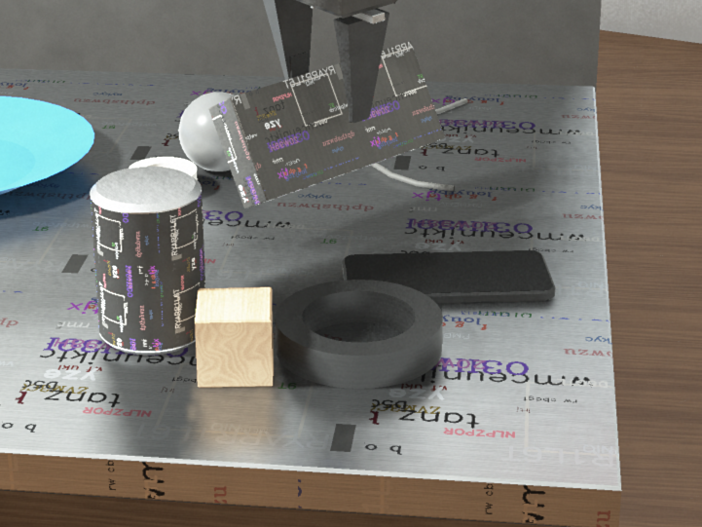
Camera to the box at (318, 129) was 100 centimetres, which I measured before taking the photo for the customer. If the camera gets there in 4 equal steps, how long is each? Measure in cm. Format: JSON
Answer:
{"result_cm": 25}
